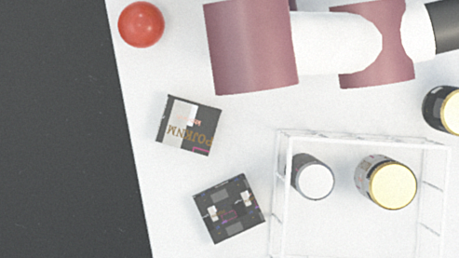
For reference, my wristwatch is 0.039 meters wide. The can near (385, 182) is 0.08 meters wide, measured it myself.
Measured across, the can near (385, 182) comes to 0.08 meters.
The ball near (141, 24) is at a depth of 2.18 meters.
